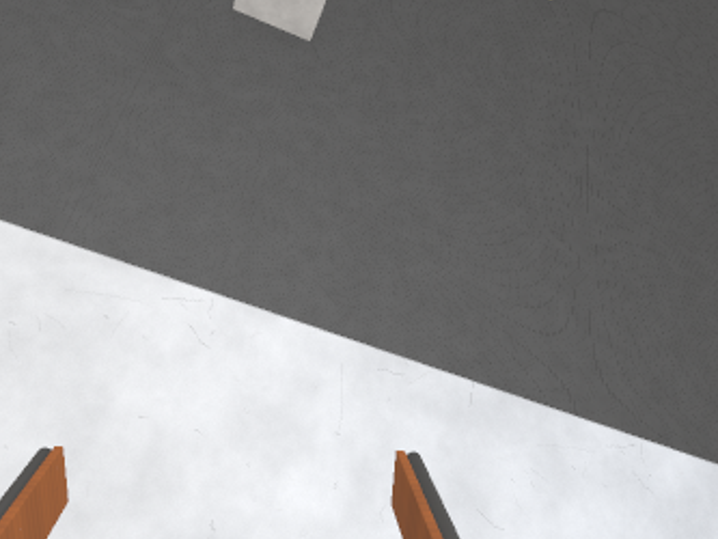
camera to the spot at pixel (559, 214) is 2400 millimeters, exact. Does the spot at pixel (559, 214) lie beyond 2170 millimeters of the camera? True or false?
True.

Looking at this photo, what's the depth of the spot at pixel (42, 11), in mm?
The depth is 1809 millimeters.

